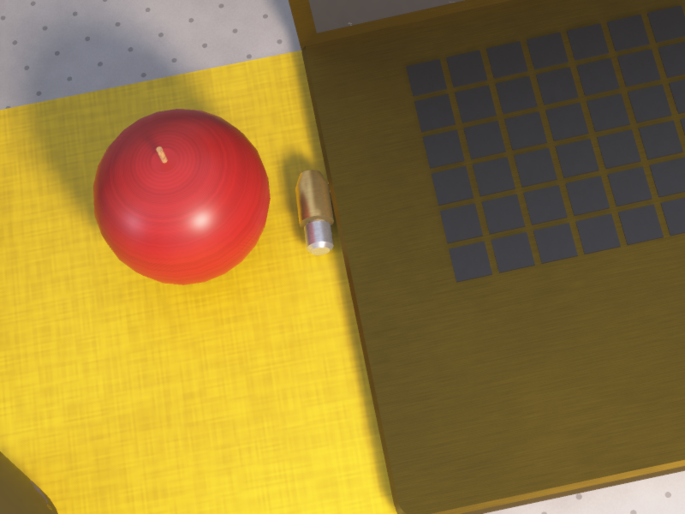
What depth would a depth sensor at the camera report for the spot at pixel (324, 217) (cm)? 72.9
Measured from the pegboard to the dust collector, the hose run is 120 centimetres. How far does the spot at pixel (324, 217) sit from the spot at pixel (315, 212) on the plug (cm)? 0.5
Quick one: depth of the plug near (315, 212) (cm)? 72.8
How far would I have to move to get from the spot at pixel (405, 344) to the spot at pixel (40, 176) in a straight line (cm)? 19.8
